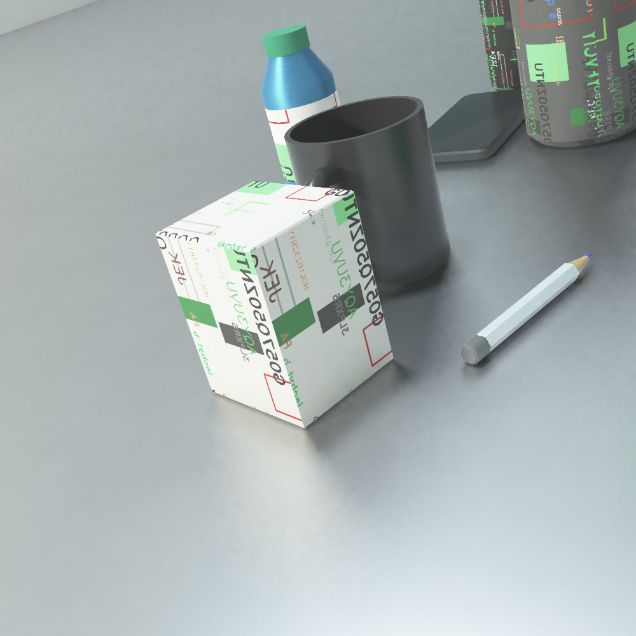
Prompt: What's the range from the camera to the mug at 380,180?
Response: 0.405 metres

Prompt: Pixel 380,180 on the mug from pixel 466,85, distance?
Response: 0.395 metres

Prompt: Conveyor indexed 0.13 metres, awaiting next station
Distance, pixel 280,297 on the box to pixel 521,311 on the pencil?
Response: 0.114 metres

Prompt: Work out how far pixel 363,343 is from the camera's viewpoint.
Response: 0.354 metres

